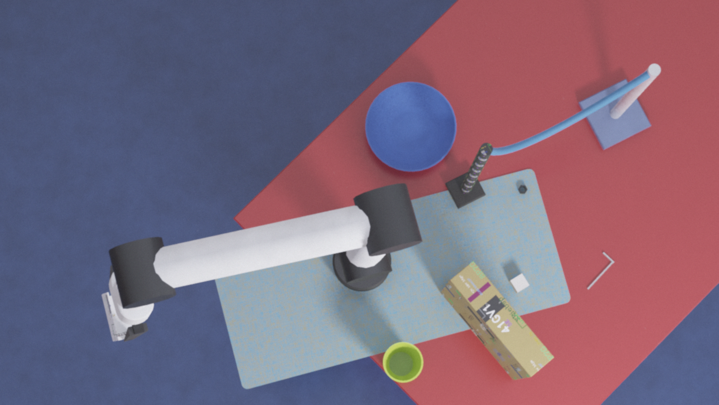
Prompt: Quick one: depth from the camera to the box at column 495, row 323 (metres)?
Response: 2.53

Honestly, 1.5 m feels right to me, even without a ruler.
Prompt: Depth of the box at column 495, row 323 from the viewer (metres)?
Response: 2.53

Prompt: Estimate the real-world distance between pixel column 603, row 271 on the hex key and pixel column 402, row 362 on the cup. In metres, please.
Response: 0.43

